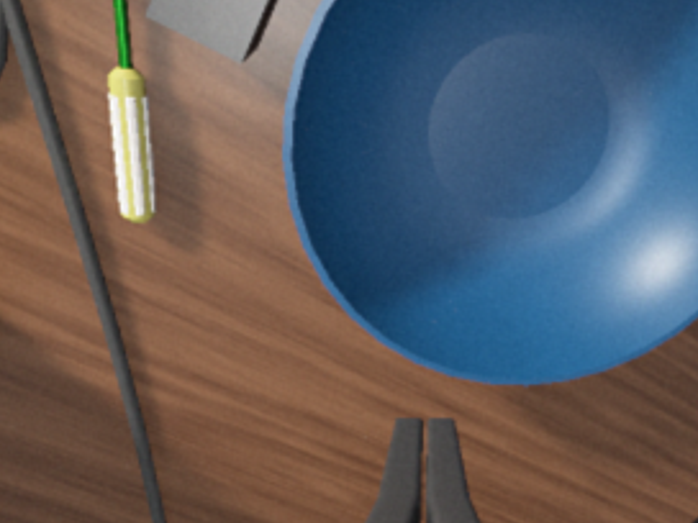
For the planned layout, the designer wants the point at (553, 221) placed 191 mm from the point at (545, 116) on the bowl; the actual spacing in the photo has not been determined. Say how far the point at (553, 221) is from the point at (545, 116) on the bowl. Approximately 48 mm.
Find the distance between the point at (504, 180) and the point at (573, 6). Approximately 76 mm.
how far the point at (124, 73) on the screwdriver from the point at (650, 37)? Approximately 205 mm.
